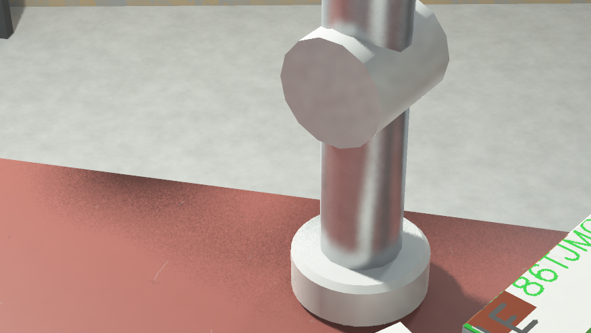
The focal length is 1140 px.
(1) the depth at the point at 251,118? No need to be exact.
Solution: 108 inches.
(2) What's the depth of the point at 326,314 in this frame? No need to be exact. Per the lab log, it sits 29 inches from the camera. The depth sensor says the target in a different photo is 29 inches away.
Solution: 29 inches.
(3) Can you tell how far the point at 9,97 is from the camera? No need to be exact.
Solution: 111 inches.
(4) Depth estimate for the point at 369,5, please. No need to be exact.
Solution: 25 inches.
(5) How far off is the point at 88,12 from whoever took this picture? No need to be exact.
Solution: 126 inches.
